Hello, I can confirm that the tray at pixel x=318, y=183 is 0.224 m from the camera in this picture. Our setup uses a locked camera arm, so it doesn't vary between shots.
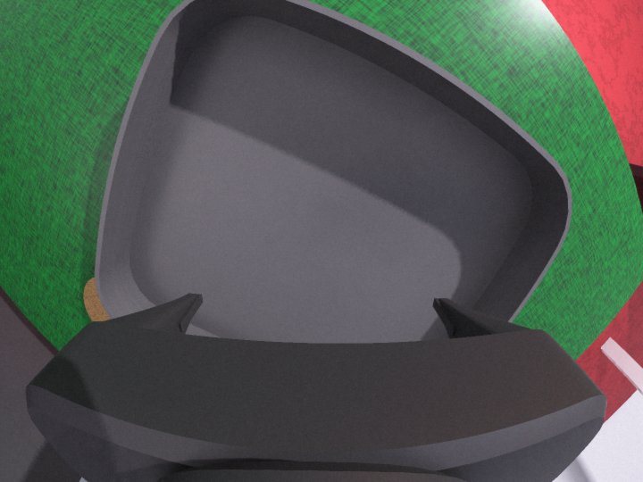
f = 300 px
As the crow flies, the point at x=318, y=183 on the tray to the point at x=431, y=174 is 0.091 m.
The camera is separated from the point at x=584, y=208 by 0.231 m.
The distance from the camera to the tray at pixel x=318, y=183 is 0.224 m.
